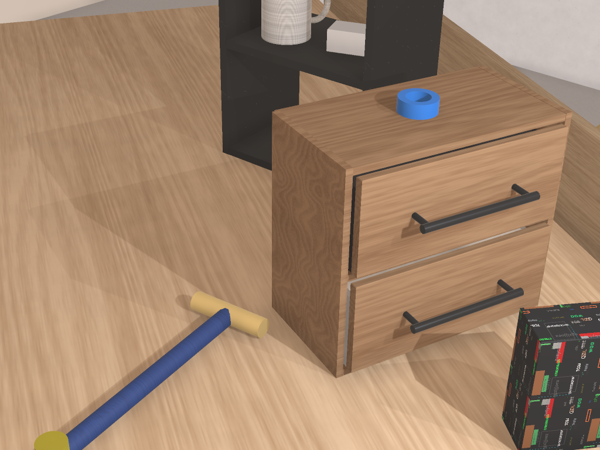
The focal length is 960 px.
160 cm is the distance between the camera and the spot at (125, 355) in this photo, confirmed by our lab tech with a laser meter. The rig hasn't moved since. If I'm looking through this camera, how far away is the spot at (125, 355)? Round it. 160 cm.
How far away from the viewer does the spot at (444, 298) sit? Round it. Around 158 cm.
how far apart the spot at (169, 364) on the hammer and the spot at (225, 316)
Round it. Around 15 cm.
